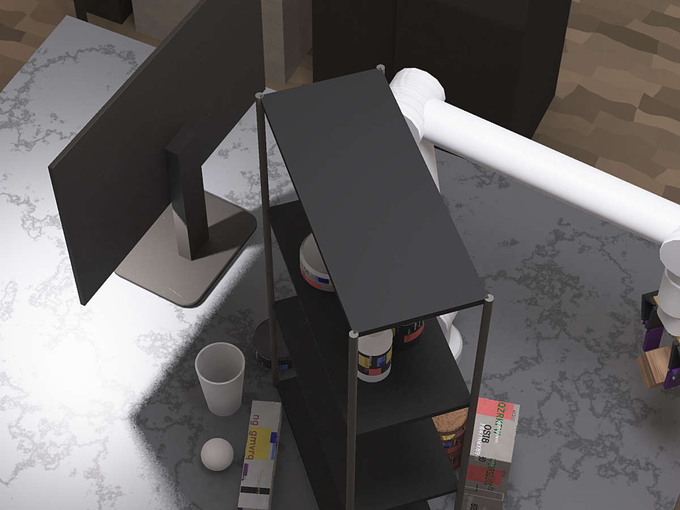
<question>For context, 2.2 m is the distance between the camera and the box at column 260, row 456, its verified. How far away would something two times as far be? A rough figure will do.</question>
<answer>4.4 m</answer>
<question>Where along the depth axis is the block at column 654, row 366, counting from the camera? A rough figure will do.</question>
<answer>2.1 m</answer>
